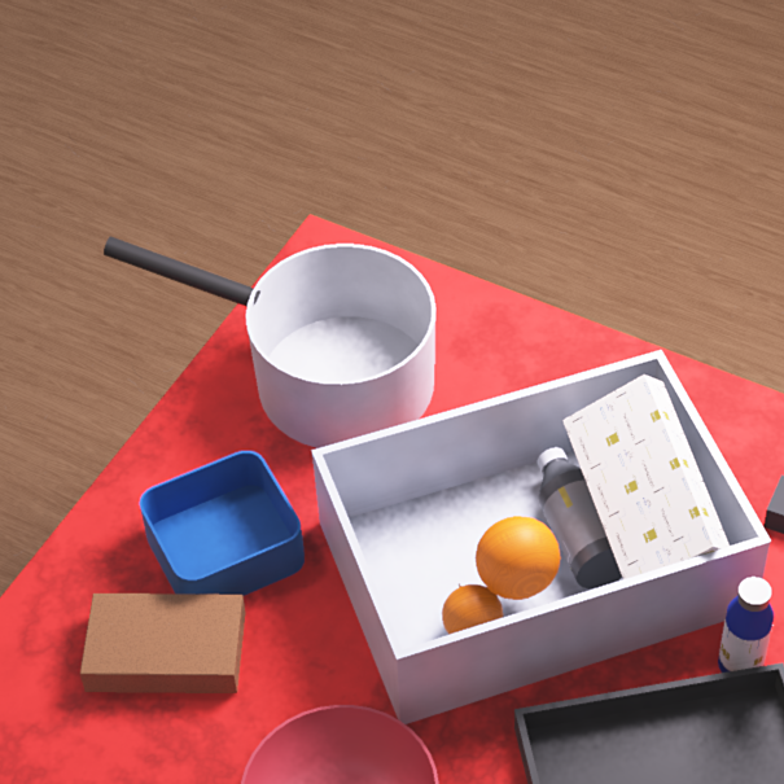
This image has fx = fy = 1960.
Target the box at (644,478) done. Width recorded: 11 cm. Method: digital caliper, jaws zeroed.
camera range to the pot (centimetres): 229
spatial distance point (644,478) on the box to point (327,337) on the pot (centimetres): 48
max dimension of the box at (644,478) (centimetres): 19
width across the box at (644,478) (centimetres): 11
